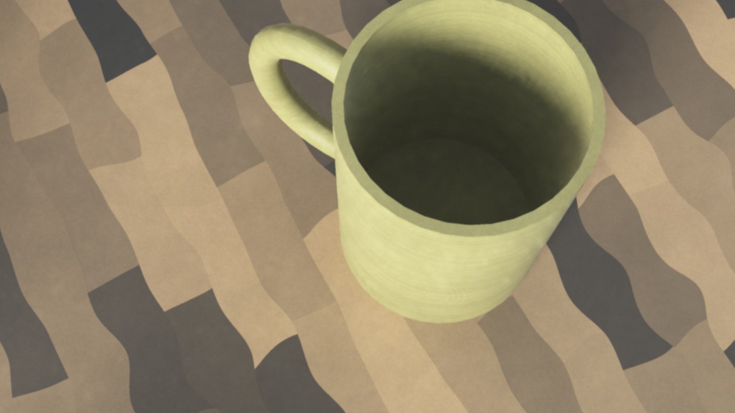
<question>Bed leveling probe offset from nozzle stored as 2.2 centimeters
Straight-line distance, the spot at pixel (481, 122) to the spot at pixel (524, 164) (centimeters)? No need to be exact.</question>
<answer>2</answer>
